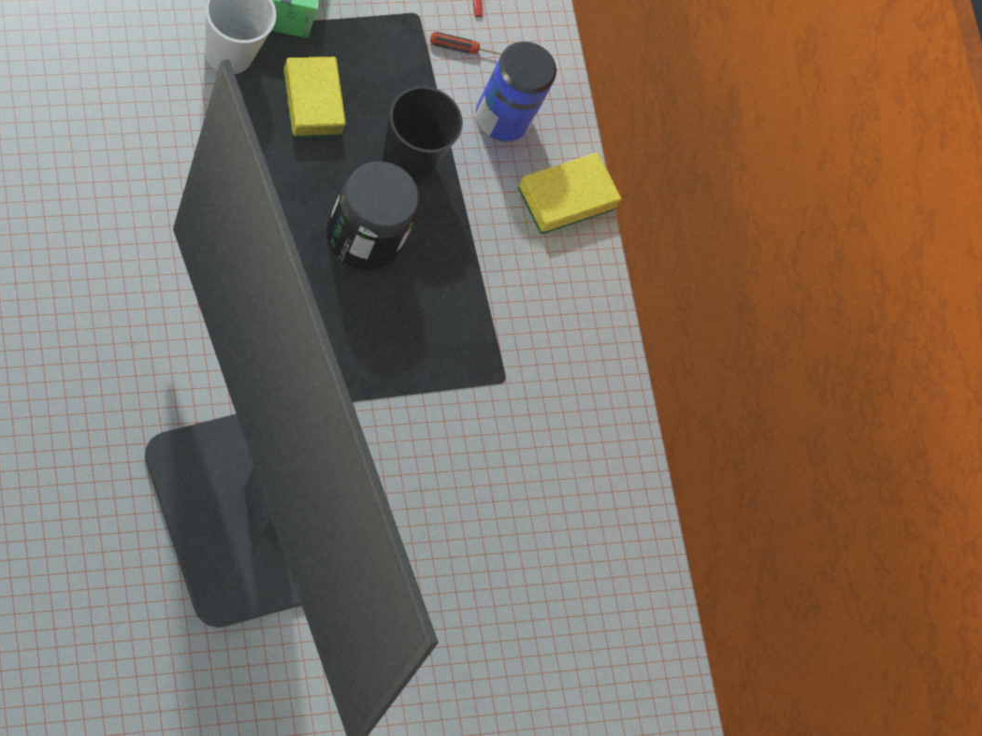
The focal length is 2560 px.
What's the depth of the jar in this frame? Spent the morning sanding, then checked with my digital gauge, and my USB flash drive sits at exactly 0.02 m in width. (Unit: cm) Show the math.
True span ≈ 8.4 cm
Endpoints: (336, 200), (409, 230)
Apparent span = √((409 - 336)² + (230 - 200)²) = 79 px
Depth = focal length × true span / apparent span = 2560 × 8.4 / 79 = 272.2 cm
